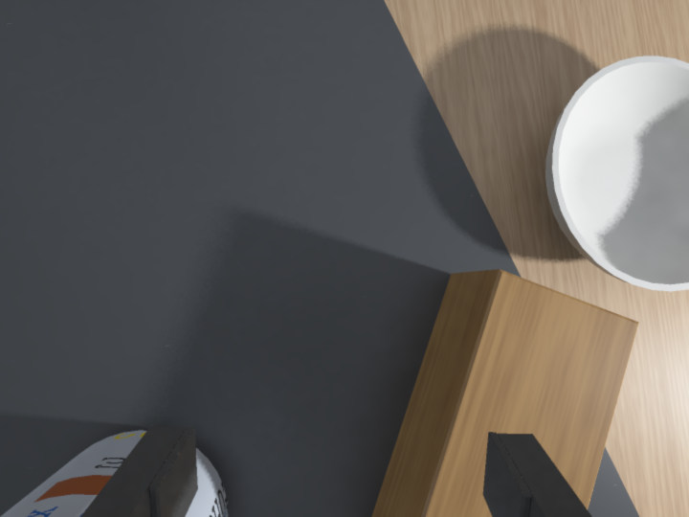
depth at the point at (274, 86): 209mm.
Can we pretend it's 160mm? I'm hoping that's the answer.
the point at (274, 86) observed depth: 209mm.
